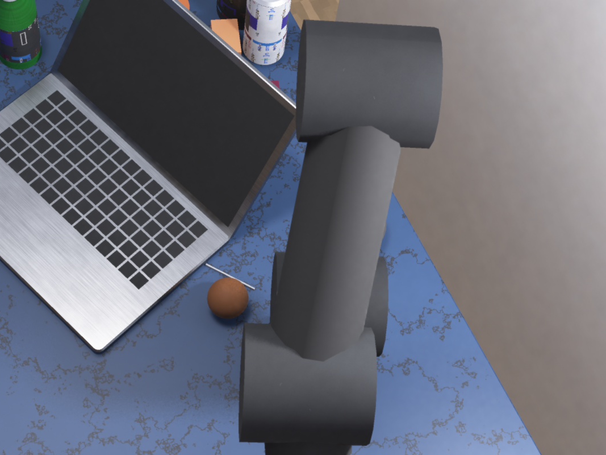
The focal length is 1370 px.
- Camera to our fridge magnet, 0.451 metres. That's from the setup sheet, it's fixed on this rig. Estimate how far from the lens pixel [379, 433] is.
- The camera is 1.539 metres from pixel [379, 433].
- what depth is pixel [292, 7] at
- It's 2.853 metres away.
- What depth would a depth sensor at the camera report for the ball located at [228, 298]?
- Approximately 1.546 metres.
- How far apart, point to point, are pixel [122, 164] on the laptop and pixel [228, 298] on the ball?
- Estimated: 0.228 metres.
